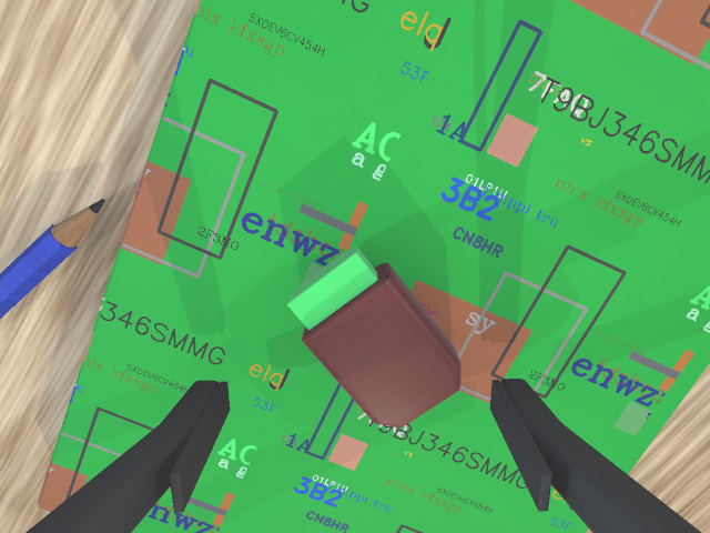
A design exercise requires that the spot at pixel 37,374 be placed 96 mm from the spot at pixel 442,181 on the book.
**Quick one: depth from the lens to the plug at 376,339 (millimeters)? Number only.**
124

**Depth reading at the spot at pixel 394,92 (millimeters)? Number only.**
123

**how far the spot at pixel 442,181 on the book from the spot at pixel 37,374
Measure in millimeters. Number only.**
146

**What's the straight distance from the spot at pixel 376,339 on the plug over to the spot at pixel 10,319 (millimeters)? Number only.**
121

